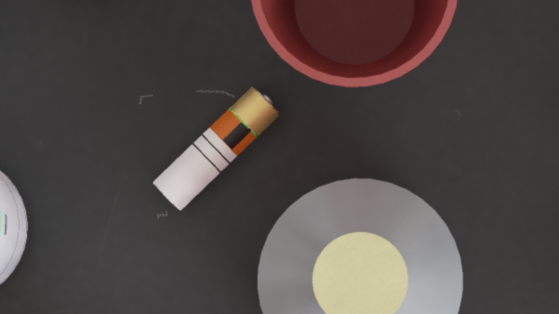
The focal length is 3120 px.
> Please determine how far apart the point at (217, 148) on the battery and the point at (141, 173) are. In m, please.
0.032
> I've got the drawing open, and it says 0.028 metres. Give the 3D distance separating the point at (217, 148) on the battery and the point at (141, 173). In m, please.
0.028
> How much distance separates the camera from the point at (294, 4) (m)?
0.974
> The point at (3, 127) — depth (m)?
0.979
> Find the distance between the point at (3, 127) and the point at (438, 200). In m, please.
0.138
